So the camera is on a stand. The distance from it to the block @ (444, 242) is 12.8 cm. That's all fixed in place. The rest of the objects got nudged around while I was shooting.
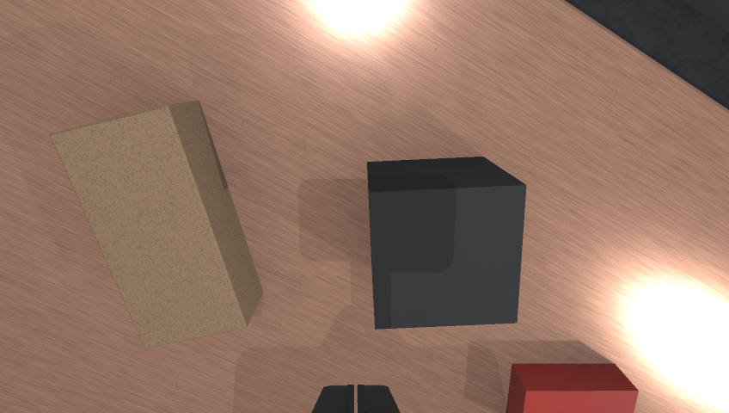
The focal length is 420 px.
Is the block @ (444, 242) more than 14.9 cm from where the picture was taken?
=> no
